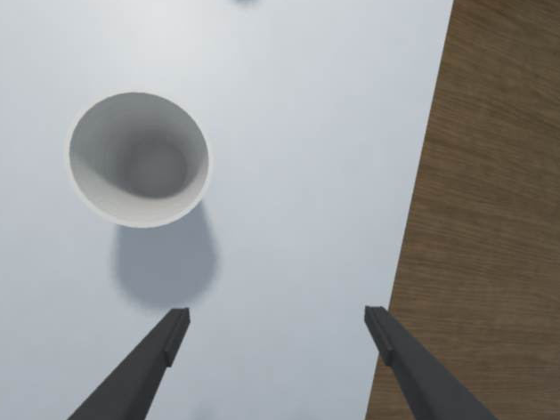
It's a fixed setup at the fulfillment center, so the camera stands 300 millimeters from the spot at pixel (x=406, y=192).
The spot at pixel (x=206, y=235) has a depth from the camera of 241 millimeters.
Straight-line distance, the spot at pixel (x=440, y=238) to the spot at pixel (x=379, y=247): 829 millimeters.
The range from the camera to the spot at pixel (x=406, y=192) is 300 millimeters.
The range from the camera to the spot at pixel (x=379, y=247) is 296 millimeters.
